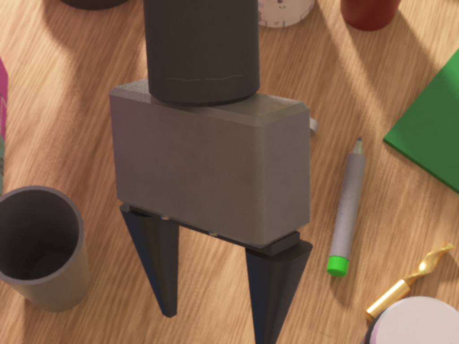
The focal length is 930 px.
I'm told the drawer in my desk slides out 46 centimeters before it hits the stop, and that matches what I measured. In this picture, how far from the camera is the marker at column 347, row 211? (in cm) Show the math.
Physical size ≈ 1.4 cm
Edge pixels: (338, 204), (357, 207)
Size in the image = √((357 − 338)² + (207 − 204)²) = 19 px
Depth = focal length × physical size / size in the image = 930 × 1.4 / 19 = 68.5 cm
